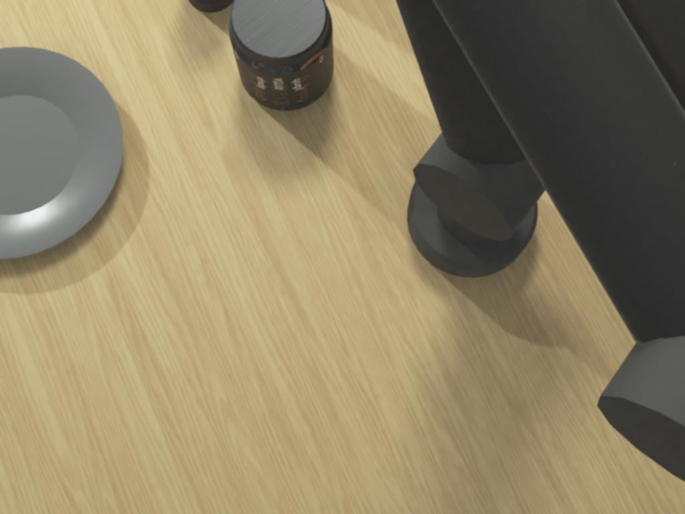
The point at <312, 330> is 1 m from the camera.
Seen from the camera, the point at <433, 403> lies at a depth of 0.979 m.
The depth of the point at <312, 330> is 1 m.
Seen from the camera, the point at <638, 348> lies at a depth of 0.483 m.
